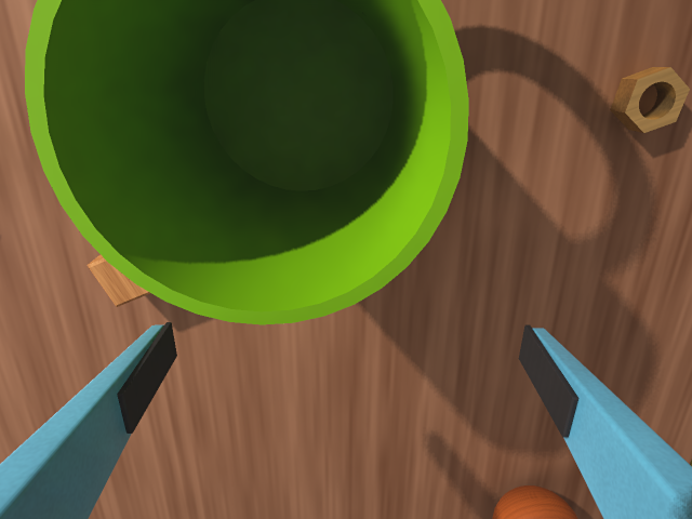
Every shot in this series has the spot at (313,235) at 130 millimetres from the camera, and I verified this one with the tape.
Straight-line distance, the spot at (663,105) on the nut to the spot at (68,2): 185 millimetres.
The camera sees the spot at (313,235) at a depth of 130 millimetres.
